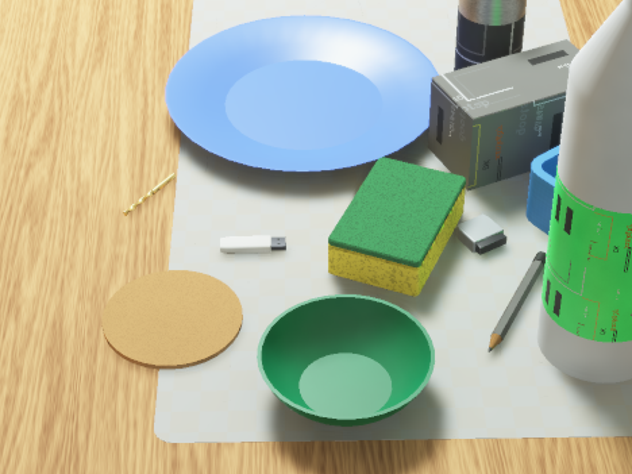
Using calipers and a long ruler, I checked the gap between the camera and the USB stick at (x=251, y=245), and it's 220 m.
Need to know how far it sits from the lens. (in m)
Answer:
It looks closer to 1.17 m, so I'd double-check that 220 m.
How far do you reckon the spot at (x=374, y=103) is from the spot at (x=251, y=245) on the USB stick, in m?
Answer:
0.224 m.
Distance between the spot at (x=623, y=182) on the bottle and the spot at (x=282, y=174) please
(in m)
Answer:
0.377 m.
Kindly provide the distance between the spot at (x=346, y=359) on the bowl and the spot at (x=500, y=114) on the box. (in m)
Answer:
0.256 m.
